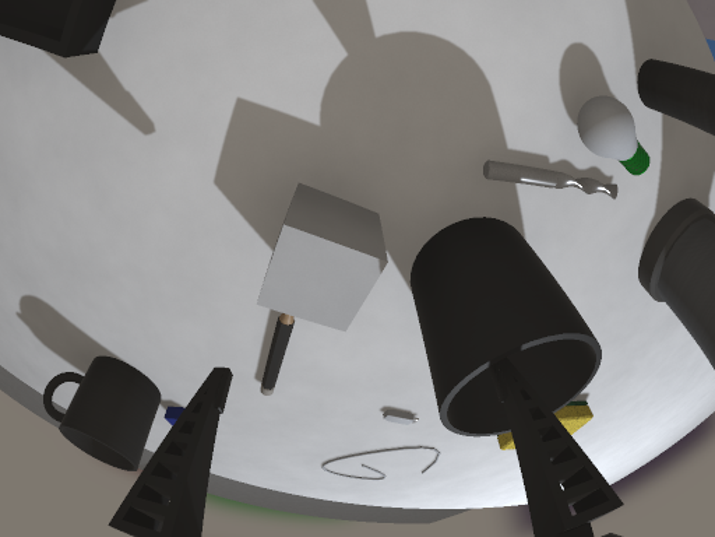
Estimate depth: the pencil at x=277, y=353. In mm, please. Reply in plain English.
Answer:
The distance from the camera to the pencil at x=277, y=353 is 213mm.
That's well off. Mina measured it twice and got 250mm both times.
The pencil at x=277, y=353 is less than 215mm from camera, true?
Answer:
no
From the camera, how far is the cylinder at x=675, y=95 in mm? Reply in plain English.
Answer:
The distance between the lens and the cylinder at x=675, y=95 is 109mm.
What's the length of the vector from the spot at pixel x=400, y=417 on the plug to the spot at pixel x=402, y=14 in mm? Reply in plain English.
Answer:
The segment joining the spot at pixel x=400, y=417 on the plug and the spot at pixel x=402, y=14 has a length of 344mm.
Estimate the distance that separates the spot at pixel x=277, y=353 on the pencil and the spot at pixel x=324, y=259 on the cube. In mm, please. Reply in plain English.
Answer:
The spot at pixel x=277, y=353 on the pencil and the spot at pixel x=324, y=259 on the cube are 130mm apart.
